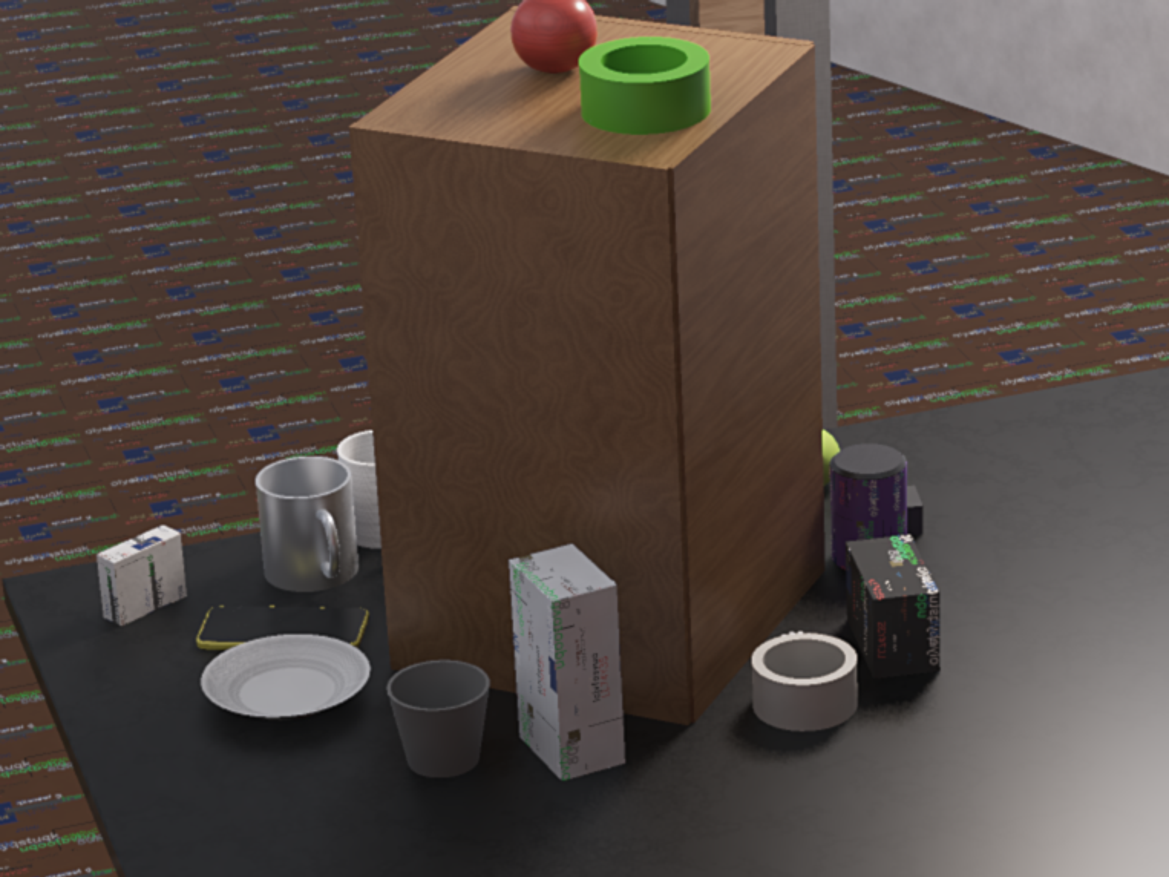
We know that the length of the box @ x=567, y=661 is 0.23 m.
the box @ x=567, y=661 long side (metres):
0.23
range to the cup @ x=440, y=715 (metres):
3.93
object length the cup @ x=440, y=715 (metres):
0.12
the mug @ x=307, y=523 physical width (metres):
0.1
